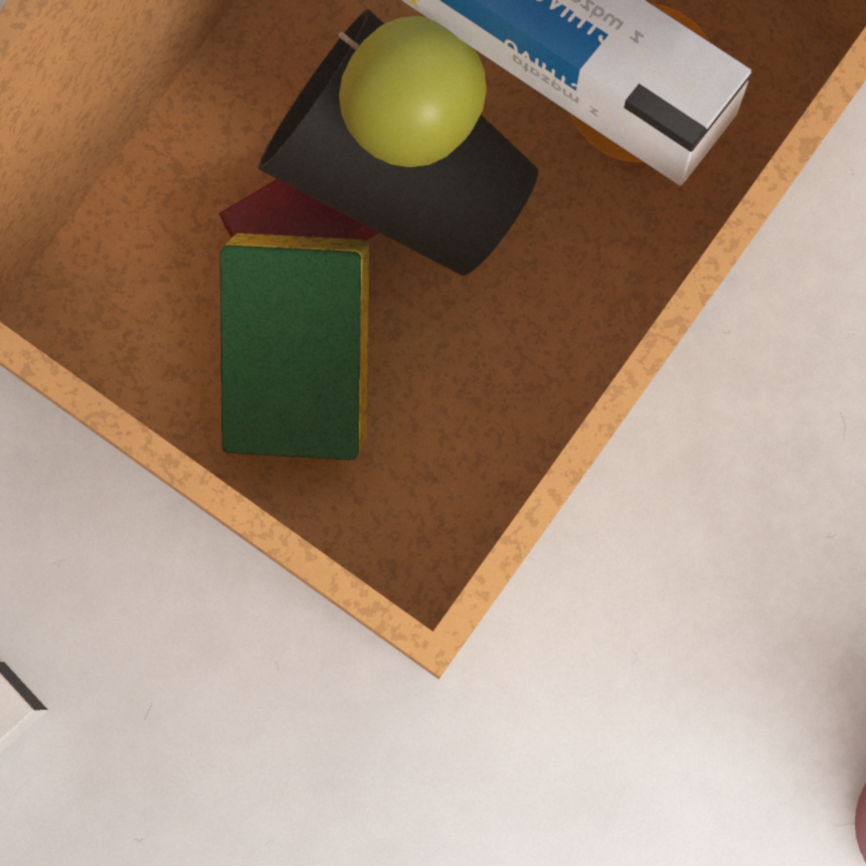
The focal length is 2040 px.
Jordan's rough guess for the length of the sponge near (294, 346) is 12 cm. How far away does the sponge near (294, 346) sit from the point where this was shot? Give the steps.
Physical size ≈ 10.6 cm
Edge pixels: (291, 456), (294, 237)
Apparent size = sqrt((294 - 291)^2 + (456 - 237)^2) = 219 px
Distance from the camera = focal length * physical size / apparent size = 2040 * 10.6 / 219 = 98.7 cm
